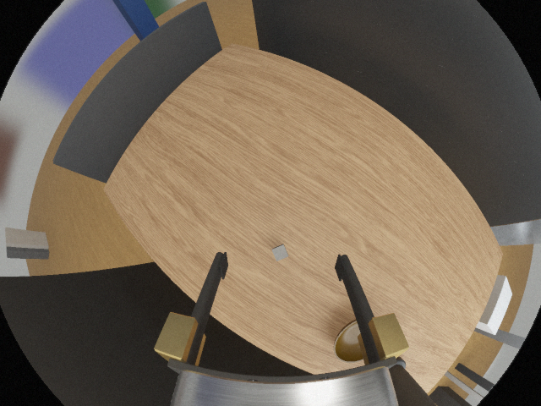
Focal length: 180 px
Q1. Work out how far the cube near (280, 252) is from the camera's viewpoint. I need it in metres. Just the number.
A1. 0.259

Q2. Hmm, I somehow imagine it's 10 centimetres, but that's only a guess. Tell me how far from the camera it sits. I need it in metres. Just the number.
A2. 0.259

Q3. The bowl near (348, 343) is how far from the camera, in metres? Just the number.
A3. 0.236

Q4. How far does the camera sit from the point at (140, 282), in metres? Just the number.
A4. 0.567

